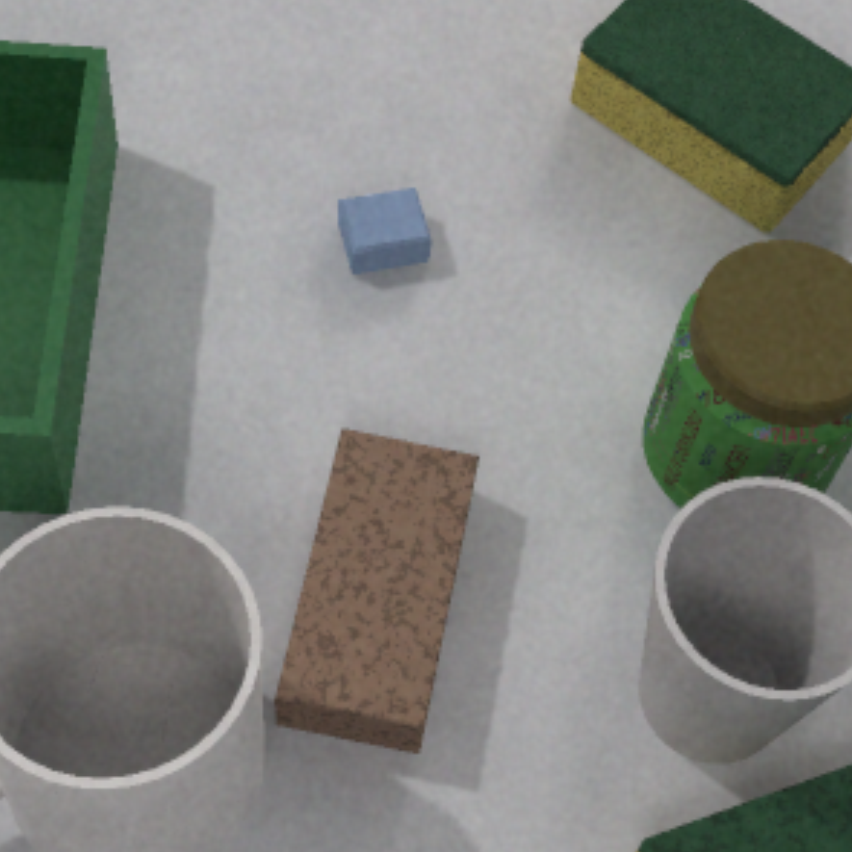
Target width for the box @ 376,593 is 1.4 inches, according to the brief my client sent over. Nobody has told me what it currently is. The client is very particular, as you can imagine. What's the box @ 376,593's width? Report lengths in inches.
1.9 inches
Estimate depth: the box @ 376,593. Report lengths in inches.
24.4 inches
